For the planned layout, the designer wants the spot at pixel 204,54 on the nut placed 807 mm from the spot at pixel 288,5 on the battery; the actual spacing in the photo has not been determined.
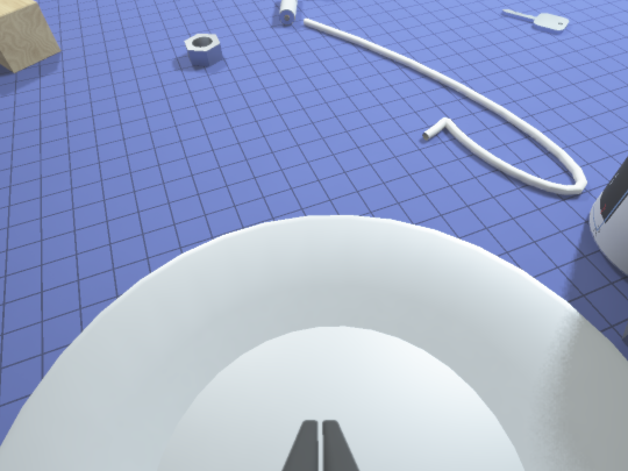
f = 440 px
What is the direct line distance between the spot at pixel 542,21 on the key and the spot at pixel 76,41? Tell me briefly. Somewhere around 401 mm.
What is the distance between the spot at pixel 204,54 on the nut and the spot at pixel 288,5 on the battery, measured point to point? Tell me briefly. Somewhere around 96 mm.
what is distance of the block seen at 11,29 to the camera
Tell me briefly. The depth is 325 mm.
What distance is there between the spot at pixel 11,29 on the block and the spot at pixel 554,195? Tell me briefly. 398 mm
